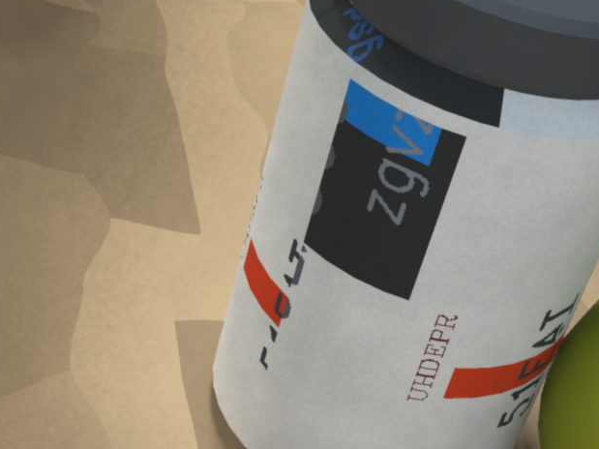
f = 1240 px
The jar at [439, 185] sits 215mm from the camera.
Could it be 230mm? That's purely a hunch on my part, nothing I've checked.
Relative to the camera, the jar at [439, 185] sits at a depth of 215mm.
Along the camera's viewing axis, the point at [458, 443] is 253mm out.
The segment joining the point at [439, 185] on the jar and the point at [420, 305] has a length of 26mm.
